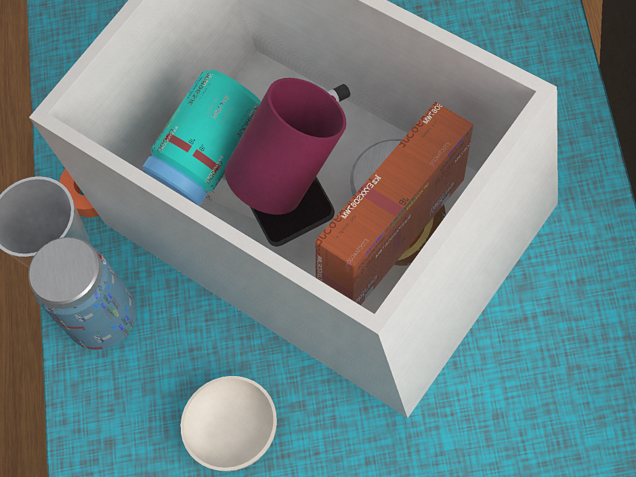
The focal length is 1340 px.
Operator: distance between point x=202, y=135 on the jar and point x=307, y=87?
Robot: 107 millimetres.
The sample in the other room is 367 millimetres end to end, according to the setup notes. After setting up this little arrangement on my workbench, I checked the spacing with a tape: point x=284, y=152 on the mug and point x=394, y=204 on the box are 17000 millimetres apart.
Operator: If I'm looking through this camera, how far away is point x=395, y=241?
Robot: 1157 millimetres.
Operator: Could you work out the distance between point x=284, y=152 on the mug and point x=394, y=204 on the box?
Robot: It looks closer to 108 millimetres, so I'd double-check that 17000 millimetres.
